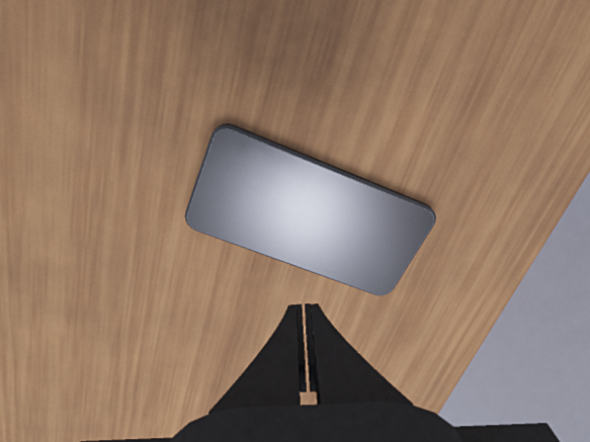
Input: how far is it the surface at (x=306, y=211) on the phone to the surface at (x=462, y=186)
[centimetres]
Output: Roughly 9.7 cm
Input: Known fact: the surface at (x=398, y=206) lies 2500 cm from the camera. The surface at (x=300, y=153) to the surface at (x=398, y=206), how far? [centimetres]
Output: Roughly 6.7 cm
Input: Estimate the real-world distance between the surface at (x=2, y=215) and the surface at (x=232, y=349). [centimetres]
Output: Roughly 17.5 cm
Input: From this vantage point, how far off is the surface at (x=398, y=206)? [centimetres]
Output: It looks closer to 23.8 cm, so I'd double-check that 2500 cm.
